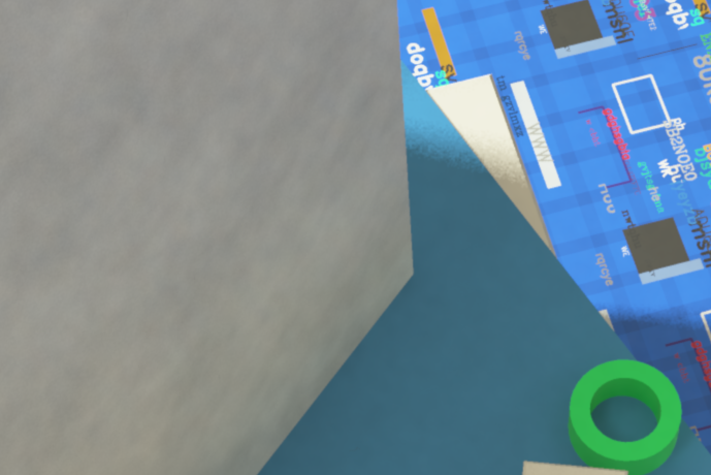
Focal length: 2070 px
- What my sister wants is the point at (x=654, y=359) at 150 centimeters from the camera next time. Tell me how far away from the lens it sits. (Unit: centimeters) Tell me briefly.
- It's 182.2 centimeters away.
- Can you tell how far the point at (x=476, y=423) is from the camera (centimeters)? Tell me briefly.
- About 94.3 centimeters from the camera.
